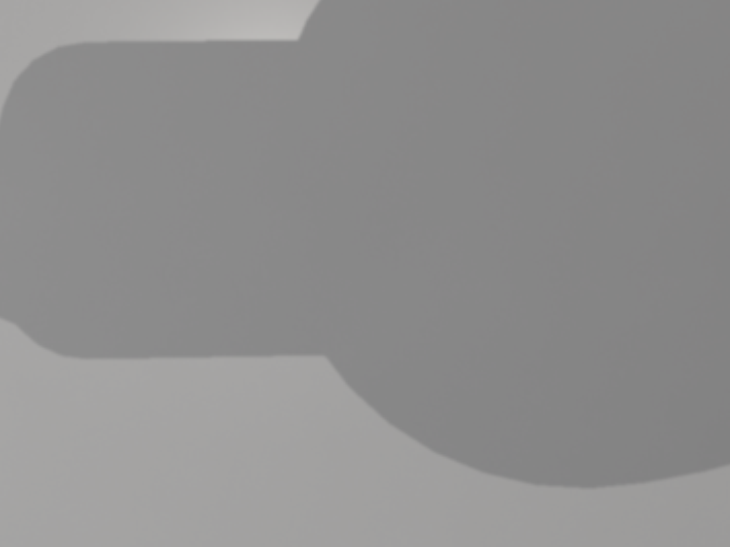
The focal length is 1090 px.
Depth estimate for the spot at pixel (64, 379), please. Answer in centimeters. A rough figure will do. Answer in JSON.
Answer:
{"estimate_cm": 19}
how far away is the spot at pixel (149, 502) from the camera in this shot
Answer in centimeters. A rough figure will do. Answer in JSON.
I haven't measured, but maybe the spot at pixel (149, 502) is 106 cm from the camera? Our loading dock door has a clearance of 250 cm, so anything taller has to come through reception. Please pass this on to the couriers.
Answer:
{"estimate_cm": 19}
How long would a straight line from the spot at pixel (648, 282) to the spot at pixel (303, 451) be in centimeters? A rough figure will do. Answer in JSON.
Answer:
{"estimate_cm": 7}
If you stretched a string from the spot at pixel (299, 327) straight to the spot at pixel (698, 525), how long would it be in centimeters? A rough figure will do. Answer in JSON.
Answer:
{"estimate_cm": 8}
